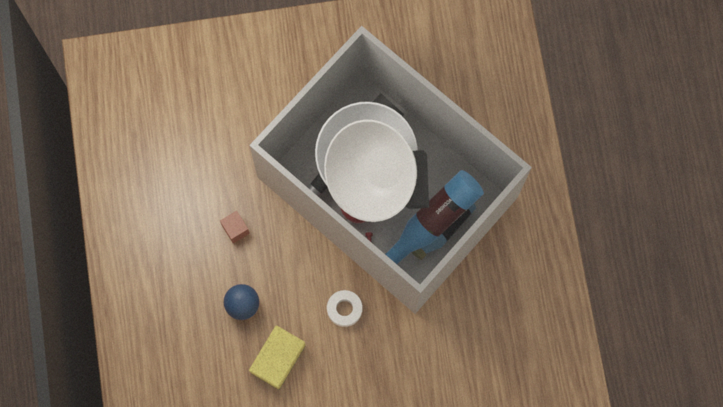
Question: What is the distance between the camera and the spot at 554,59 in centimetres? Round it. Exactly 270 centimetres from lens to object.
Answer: 270

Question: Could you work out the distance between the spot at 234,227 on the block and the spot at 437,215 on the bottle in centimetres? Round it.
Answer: 29

